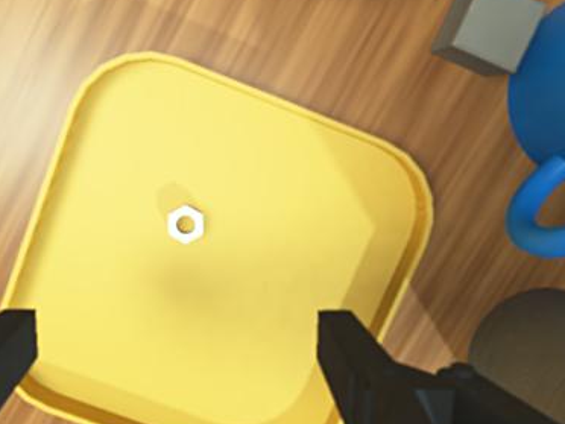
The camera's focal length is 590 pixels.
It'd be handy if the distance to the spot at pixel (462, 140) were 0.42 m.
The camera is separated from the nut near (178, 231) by 0.23 m.
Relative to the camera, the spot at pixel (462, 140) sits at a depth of 0.25 m.
